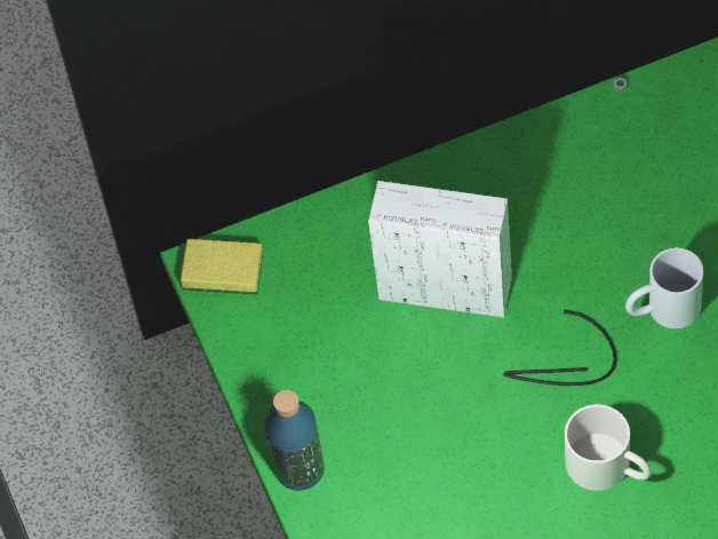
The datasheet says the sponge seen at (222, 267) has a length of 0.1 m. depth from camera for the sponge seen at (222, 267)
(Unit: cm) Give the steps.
Real span = 10.0 cm (as stated)
Edges: (182, 264), (260, 269)
Span in the image = √((260 − 182)² + (269 − 264)²) = 78 px
Focal length ≈ 2970 px
Distance from the camera = focal length × real span / span in the image = 2970 × 10.0 / 78 = 380.8 cm
